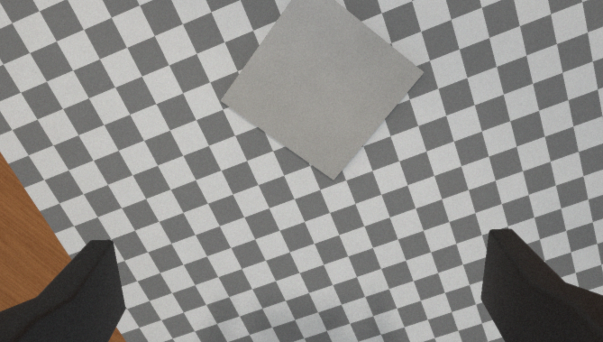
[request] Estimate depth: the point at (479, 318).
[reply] 38 centimeters
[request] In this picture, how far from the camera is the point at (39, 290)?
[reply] 38 centimeters
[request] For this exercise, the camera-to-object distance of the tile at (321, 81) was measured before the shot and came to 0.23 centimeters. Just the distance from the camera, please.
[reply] I think there's been a mix-up: it looks like 31 centimeters, not 0.23 centimeters.
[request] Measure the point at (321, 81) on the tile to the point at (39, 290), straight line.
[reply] 26 centimeters
